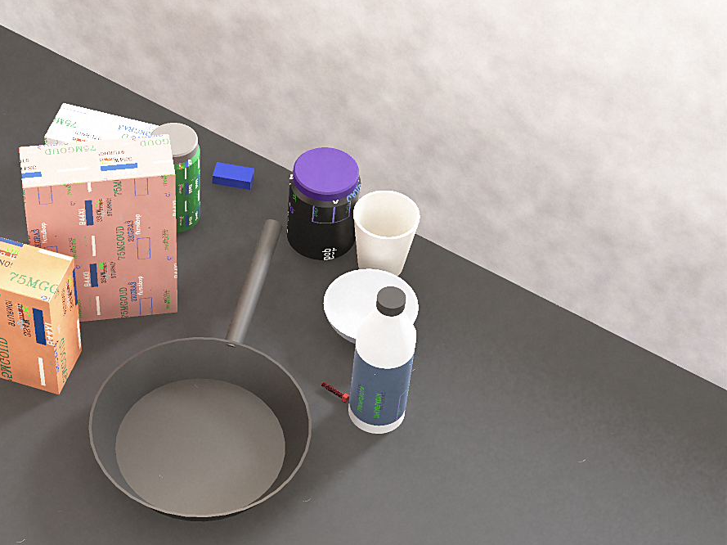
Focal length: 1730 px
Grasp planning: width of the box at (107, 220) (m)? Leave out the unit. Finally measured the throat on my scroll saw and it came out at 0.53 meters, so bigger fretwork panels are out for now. 0.16
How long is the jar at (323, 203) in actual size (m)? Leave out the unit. 0.13
